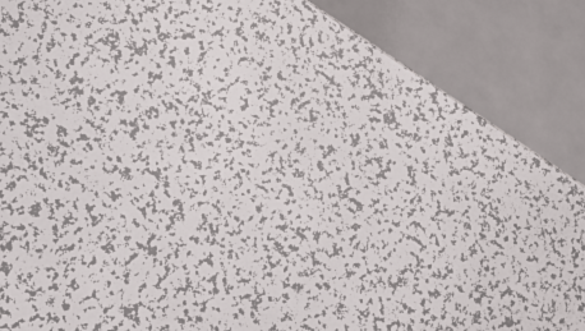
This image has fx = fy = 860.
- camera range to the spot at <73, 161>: 229 mm
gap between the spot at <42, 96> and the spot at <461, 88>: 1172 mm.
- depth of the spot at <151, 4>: 245 mm
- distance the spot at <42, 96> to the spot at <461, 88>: 1172 mm
